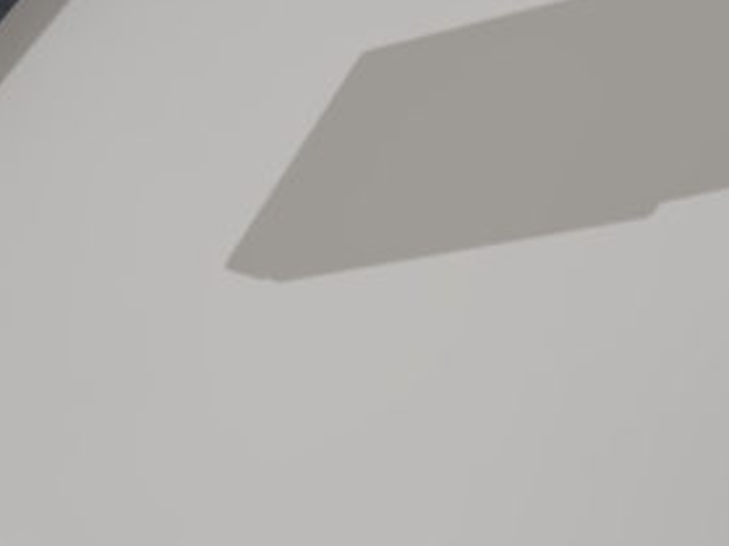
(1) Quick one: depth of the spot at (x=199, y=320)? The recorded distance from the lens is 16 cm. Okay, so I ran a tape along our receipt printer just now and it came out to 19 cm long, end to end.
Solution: 16 cm.
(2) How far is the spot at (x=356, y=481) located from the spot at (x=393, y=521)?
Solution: Around 0.8 cm.
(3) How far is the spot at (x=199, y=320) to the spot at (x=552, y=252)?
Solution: Around 5 cm.
